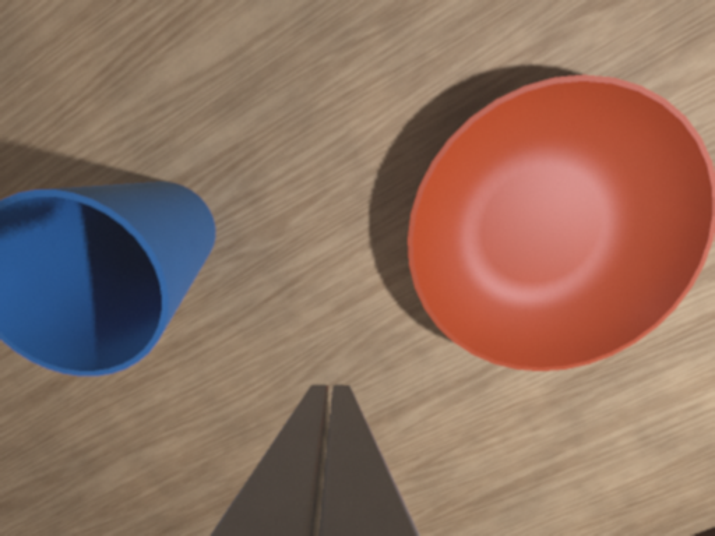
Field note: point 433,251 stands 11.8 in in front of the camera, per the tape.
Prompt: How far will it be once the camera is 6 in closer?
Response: 5.8 in

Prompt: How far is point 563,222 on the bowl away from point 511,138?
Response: 2.8 in

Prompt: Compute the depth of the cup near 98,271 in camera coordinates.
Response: 11 in

